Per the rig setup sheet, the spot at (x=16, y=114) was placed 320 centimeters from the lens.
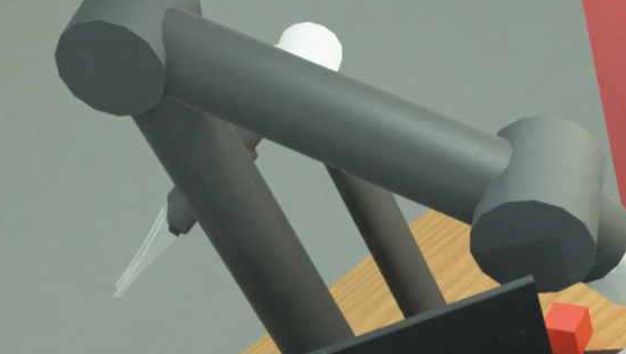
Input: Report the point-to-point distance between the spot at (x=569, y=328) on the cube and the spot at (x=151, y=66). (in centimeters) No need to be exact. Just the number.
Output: 50
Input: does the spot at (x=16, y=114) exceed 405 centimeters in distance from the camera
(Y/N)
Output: N
